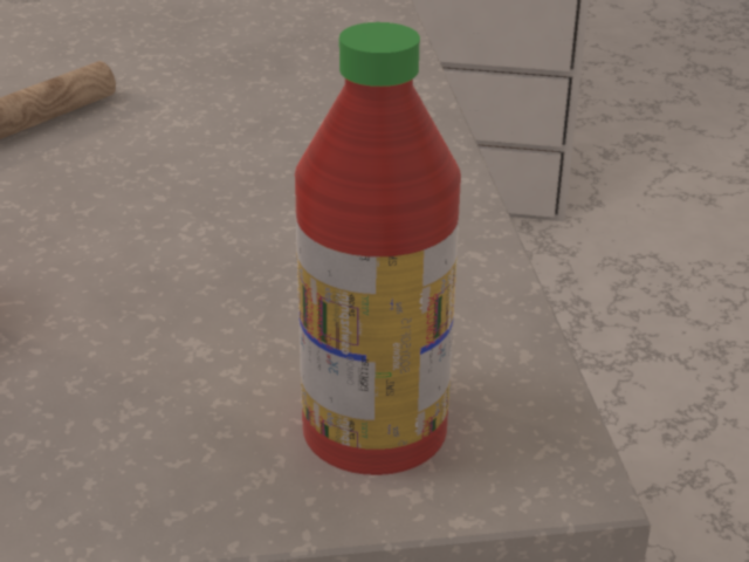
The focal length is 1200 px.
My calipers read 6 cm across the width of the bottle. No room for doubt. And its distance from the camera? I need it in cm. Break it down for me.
True size ≈ 6.0 cm (as stated)
Opposite edges: (296, 248), (457, 248)
Apparent size = 457 - 296 = 161 px
Distance = focal length × true size / apparent size = 1200 × 6.0 / 161 = 44.7 cm
